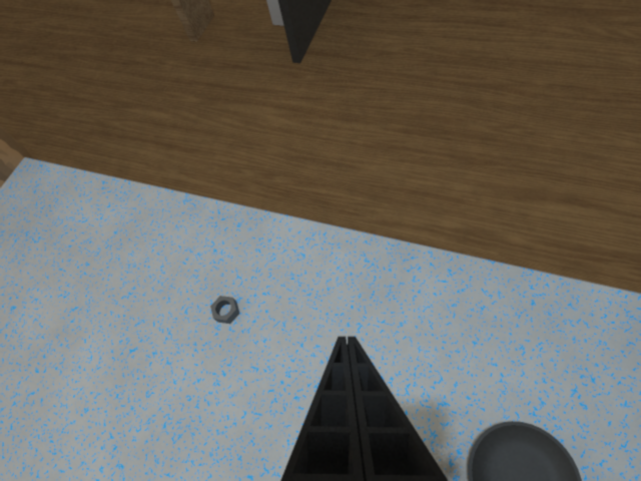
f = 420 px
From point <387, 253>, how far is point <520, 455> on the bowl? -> ~221 millimeters
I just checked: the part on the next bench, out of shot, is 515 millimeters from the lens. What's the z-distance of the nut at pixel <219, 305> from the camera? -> ~452 millimeters
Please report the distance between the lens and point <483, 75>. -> ~1513 millimeters
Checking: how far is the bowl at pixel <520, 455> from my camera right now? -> ~352 millimeters
